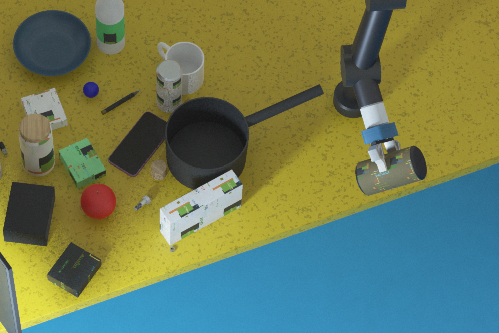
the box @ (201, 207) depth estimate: 3.9 metres
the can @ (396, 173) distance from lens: 3.69 metres
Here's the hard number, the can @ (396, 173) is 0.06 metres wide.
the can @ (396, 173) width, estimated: 0.06 metres
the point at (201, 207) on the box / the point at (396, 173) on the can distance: 0.39 metres
